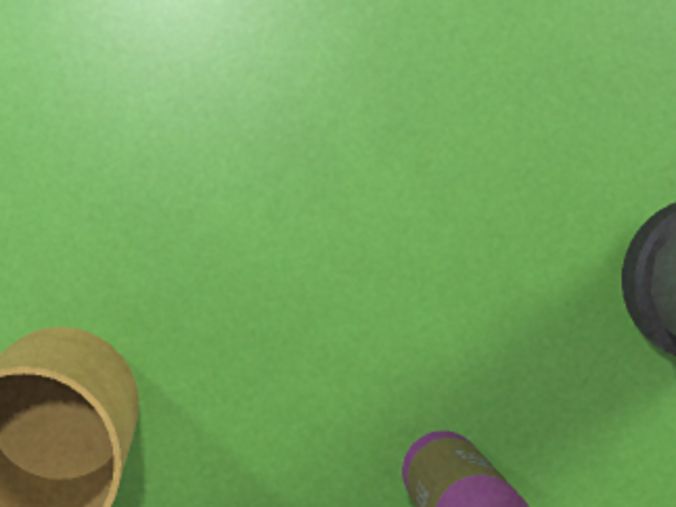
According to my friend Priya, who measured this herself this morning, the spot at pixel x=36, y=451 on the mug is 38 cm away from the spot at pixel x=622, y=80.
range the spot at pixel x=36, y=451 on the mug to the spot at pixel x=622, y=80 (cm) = 38
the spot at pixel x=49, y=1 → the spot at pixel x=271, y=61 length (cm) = 13
